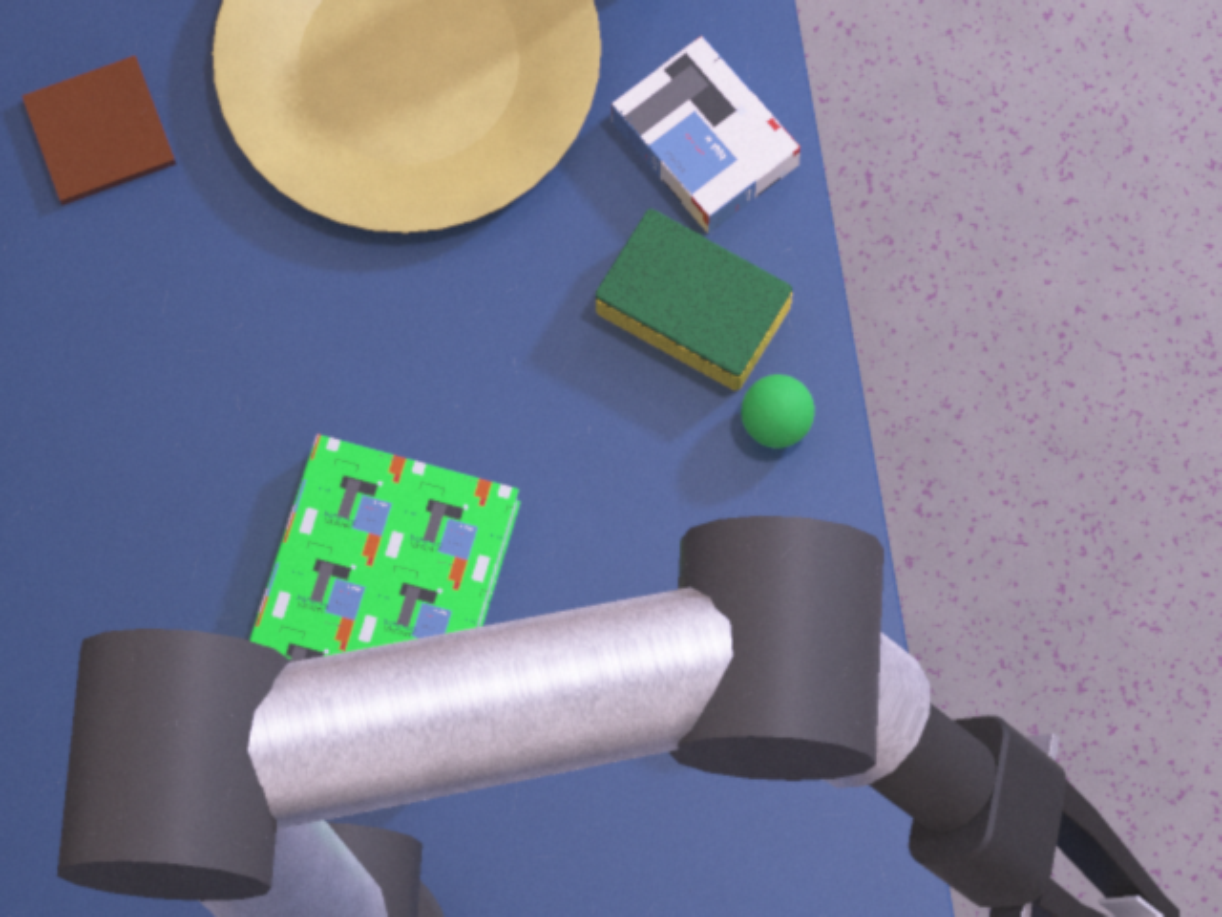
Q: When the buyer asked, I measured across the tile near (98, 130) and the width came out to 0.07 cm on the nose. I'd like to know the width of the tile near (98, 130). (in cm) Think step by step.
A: 0.07 cm can't be right, so I'll go by the picture.
Distance: about 215.6 cm
Edges: (43, 150), (155, 109)
Apparent size = sqrt((155 - 43)^2 + (150 - 109)^2) = 119 px
Focal length: about 3570 px
True size = distance * apparent size / focal length = 215.6 * 119 / 3570 = 7.2 cm
